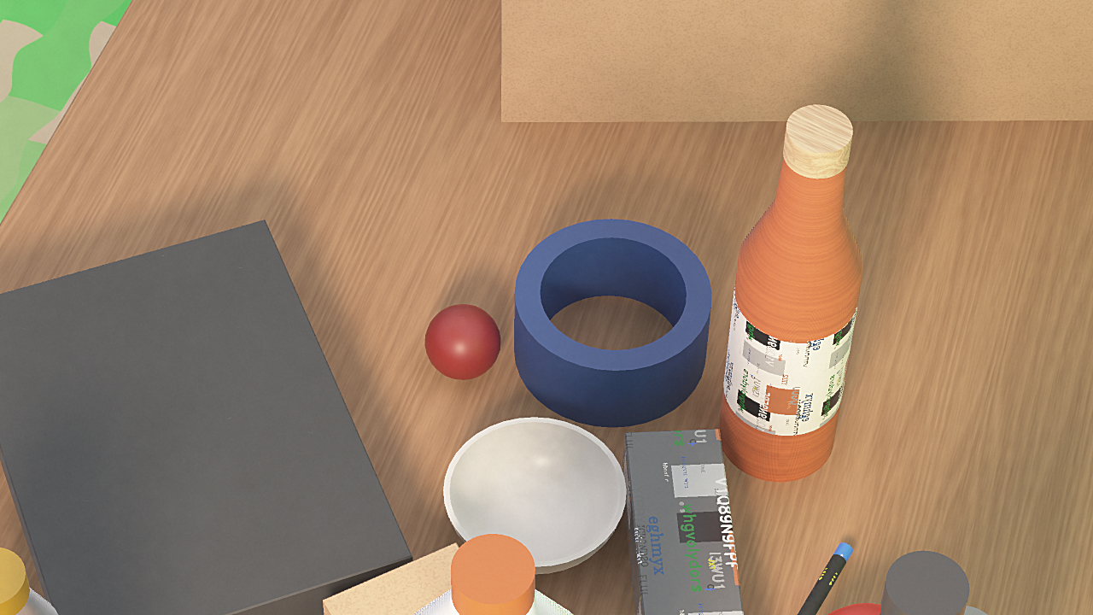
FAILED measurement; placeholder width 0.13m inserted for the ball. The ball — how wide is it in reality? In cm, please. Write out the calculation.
Distance ~ 134.3 cm
Edge pixels: (425, 342), (499, 342)
Span in pixels = 499 - 425 = 74 px
Focal length ~ 2590 px
Real span = distance * span in pixels / focal length = 134.3 * 74 / 2590 = 3.8 cm
